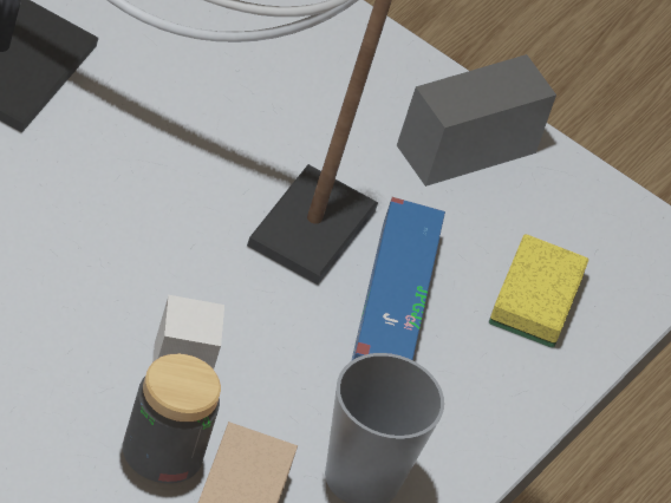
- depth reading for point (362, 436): 4.88m
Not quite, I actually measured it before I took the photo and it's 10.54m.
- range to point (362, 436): 10.54m
